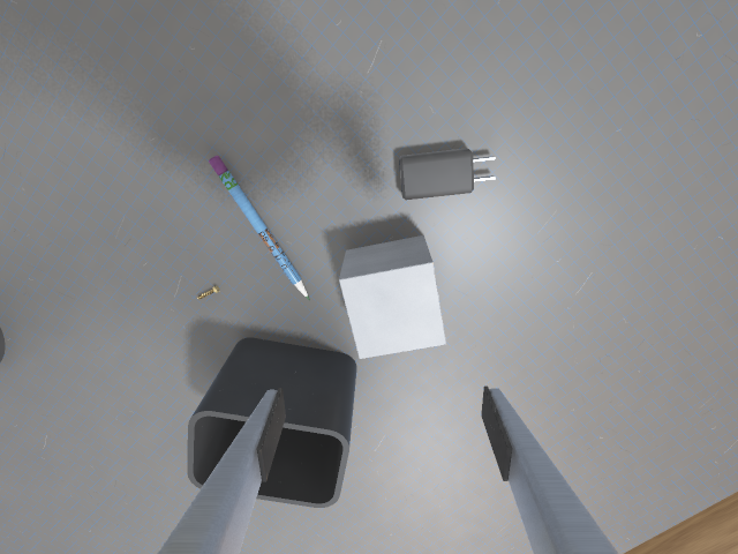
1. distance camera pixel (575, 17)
251 mm.
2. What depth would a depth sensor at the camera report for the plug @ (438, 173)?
269 mm.
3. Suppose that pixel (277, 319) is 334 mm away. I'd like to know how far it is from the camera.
334 mm.
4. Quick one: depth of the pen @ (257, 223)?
297 mm.
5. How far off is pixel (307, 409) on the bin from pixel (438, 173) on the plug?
176 mm.
